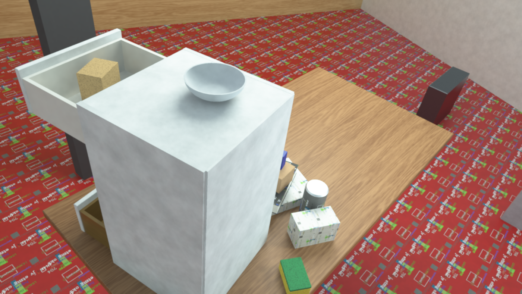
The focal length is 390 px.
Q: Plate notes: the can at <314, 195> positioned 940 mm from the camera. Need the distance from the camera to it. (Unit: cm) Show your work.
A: Depth ≈ 94.0 cm, as given
So the depth is 94.0 cm.
